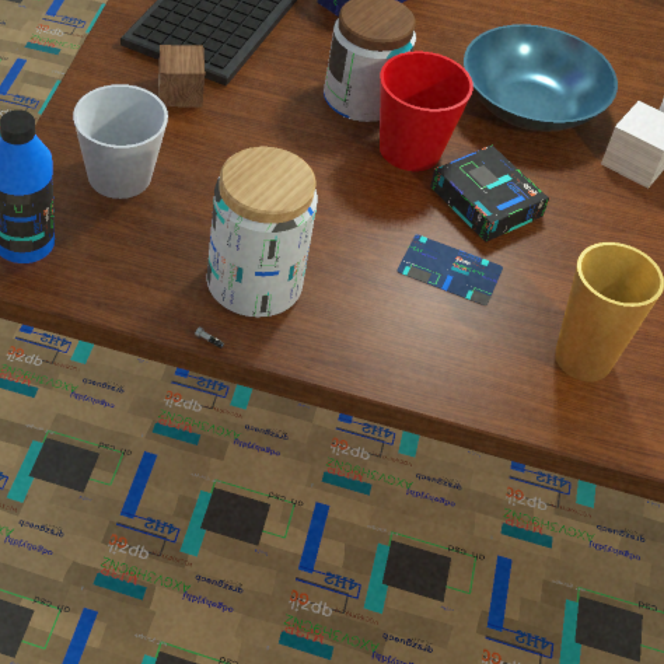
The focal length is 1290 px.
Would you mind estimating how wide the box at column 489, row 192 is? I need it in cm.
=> 8.8
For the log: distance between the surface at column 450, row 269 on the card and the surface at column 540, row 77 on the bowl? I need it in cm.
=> 30.6
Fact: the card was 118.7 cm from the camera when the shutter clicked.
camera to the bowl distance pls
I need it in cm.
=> 137.8
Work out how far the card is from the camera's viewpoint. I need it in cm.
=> 118.7
